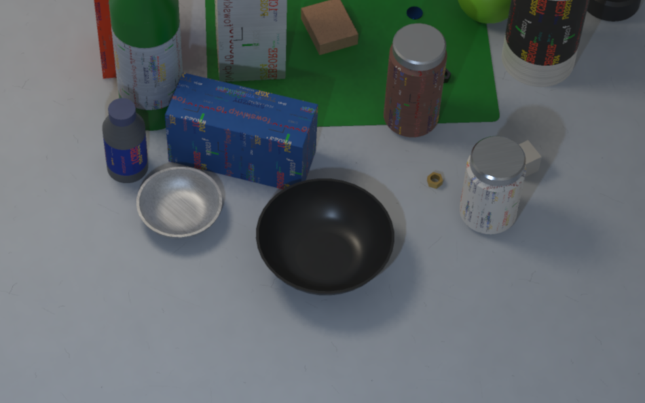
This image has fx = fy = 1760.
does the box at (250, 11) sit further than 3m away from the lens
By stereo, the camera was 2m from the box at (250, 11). No.
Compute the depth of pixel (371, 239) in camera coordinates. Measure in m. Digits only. 1.96
